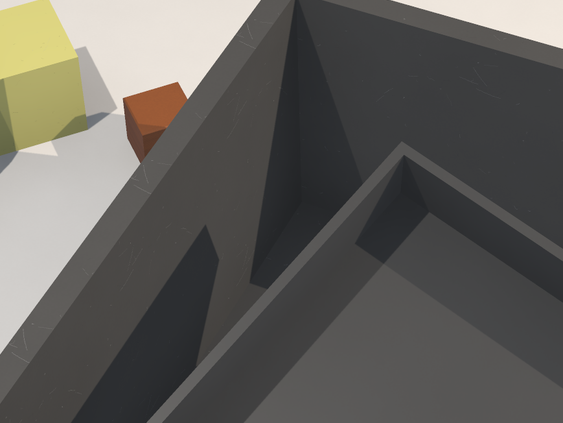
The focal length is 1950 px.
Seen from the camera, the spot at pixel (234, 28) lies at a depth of 92.7 cm.
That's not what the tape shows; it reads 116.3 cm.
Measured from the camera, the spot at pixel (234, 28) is 116.3 cm away.
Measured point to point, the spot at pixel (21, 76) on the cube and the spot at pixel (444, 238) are 28.5 cm apart.
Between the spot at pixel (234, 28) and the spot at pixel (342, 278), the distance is 31.5 cm.
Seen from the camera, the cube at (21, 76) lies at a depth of 106 cm.
